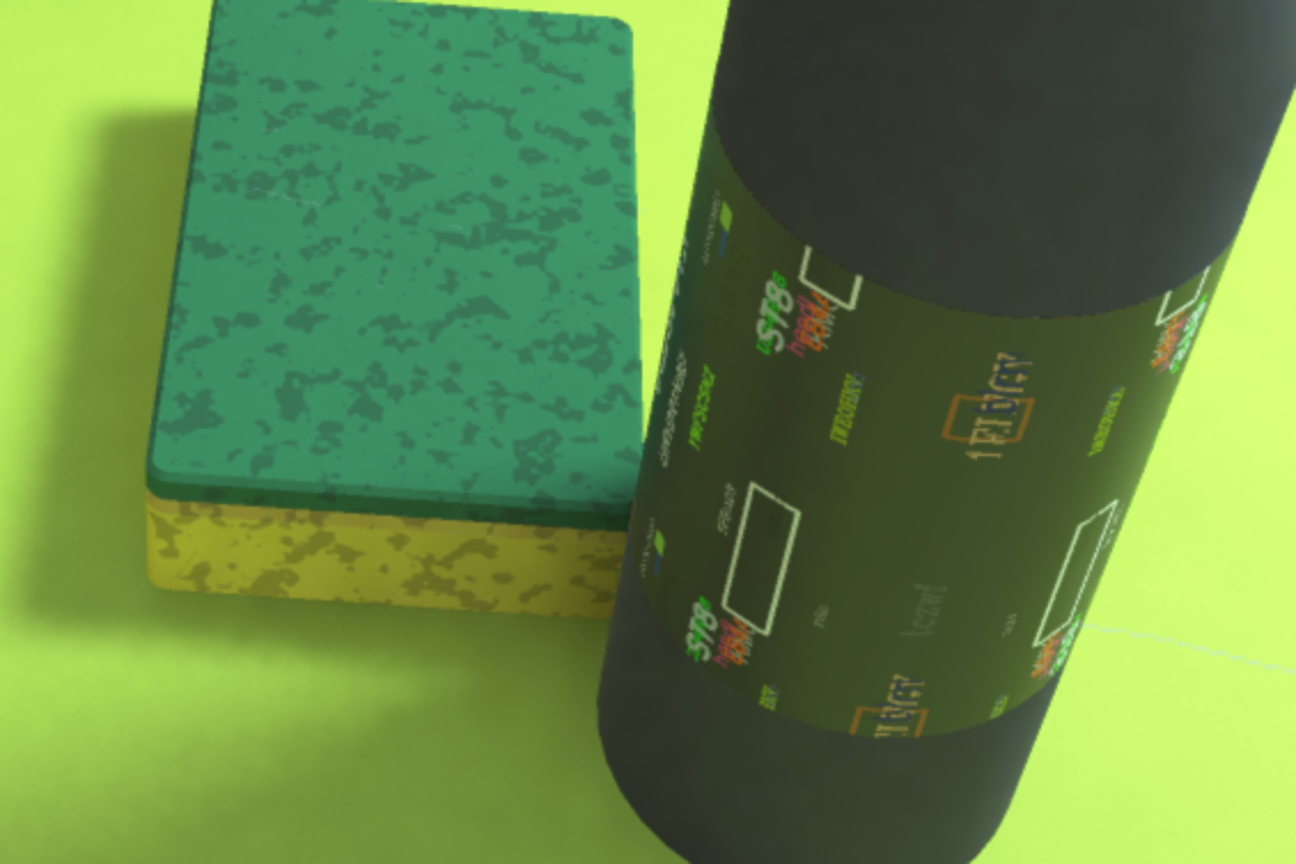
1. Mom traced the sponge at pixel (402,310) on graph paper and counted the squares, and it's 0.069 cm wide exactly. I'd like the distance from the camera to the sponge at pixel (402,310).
0.392 meters.
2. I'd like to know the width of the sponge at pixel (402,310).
It looks closer to 0.069 meters, so I'd double-check that 0.069 cm.
